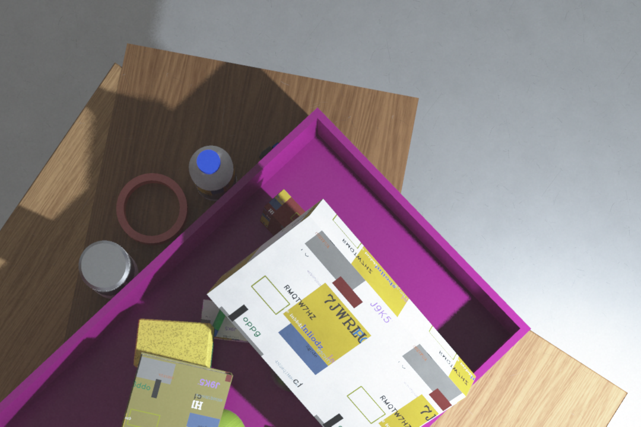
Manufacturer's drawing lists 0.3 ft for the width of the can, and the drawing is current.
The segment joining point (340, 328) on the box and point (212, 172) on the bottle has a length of 1.2 ft.
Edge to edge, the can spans 0.3 ft.
